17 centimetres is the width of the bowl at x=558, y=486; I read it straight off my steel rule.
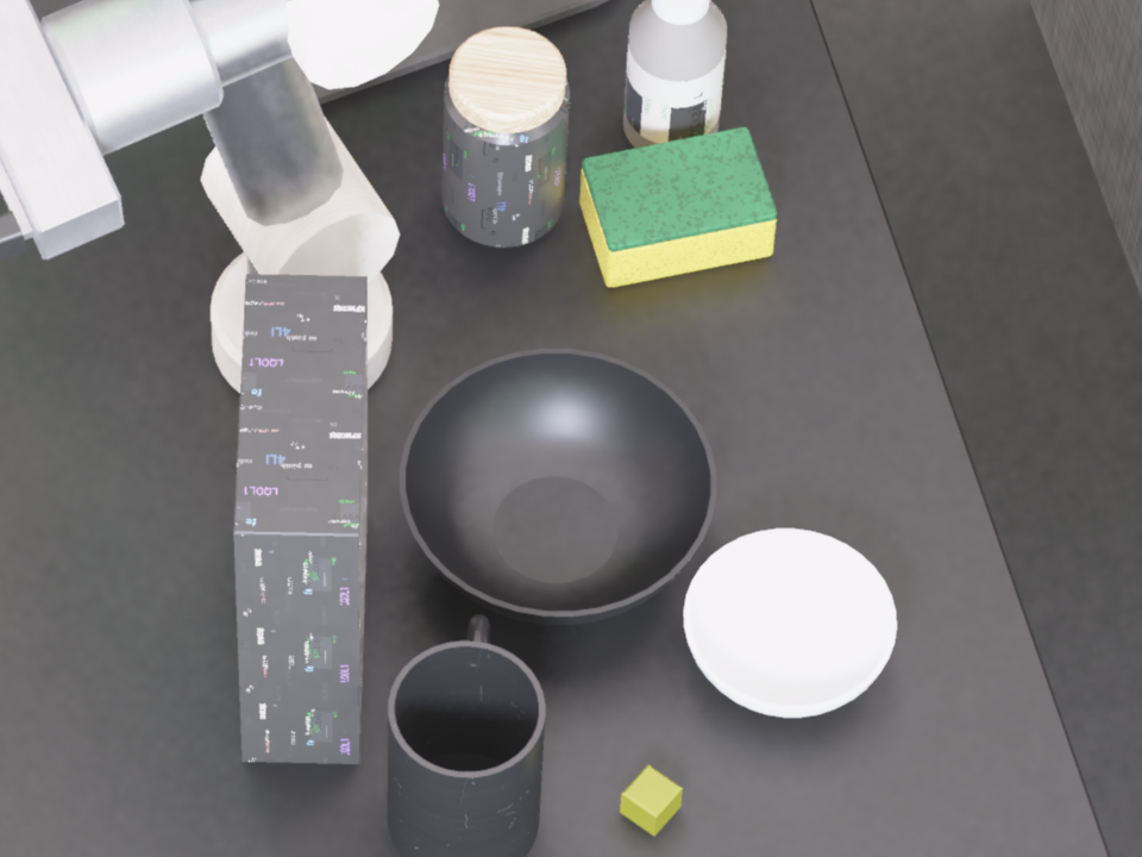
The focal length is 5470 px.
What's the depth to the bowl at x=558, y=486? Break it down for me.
Real size ~ 17.0 cm, as given
Endpoints: (400, 486), (715, 486)
Size in pixels = 715 - 400 = 315 px
Distance = focal length * real size / size in pixels = 5470 * 17.0 / 315 = 295.2 cm
